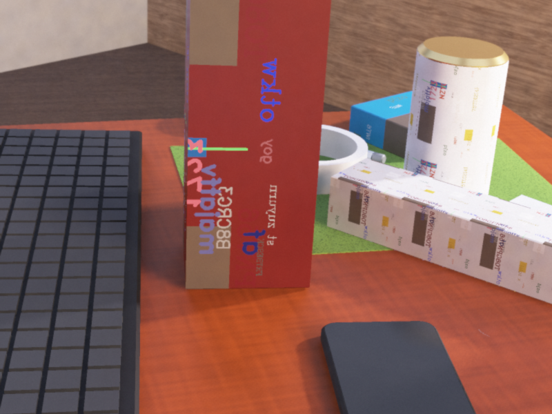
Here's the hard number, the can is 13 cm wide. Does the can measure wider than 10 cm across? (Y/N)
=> Y
